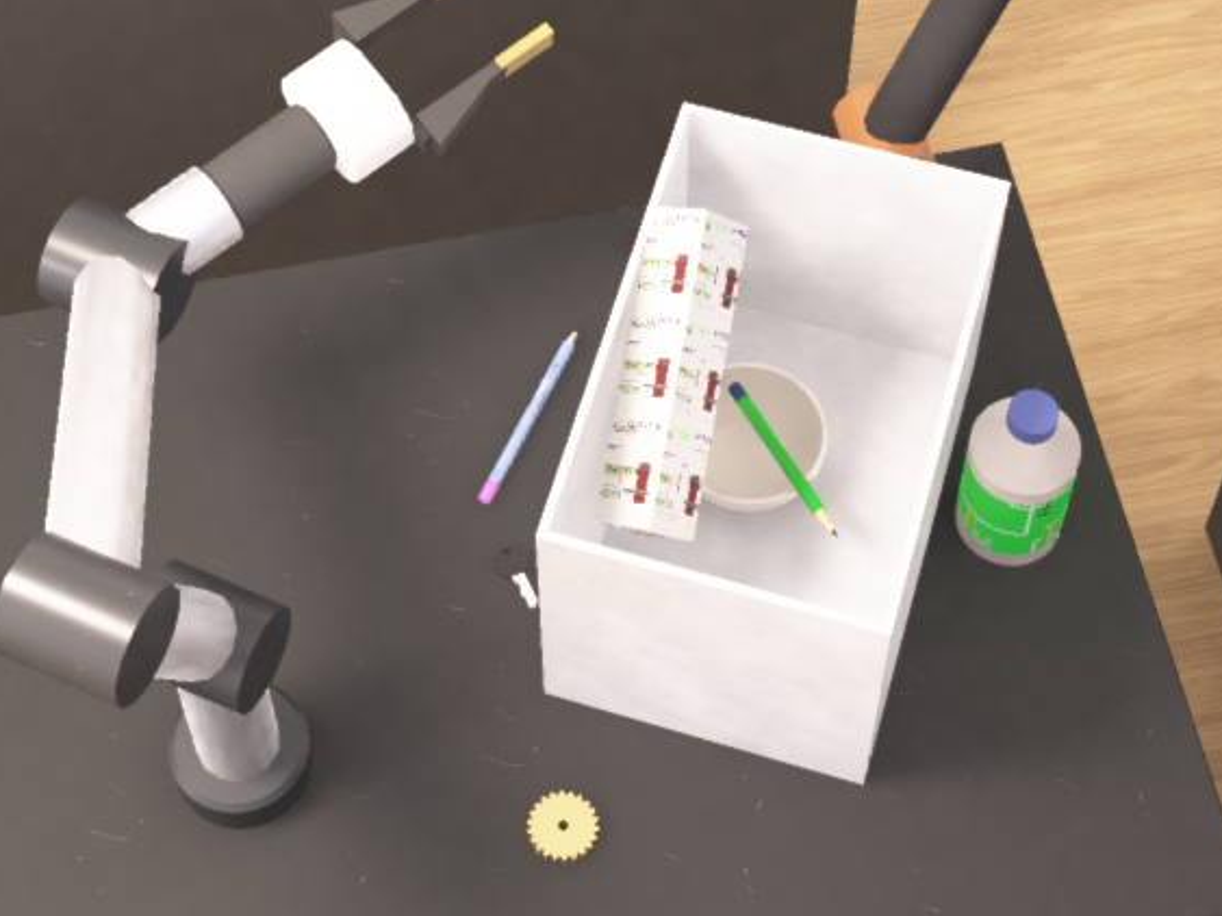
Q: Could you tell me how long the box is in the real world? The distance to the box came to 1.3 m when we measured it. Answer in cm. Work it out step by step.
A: Distance = 130.0 cm (as stated)
Endpoints: (643, 532), (701, 211)
Apparent span = √((701 - 643)² + (532 - 211)²) = 326 px
Focal length ≈ 3020 px
True span = distance × apparent span / focal length = 130.0 × 326 / 3020 = 14.0 cm
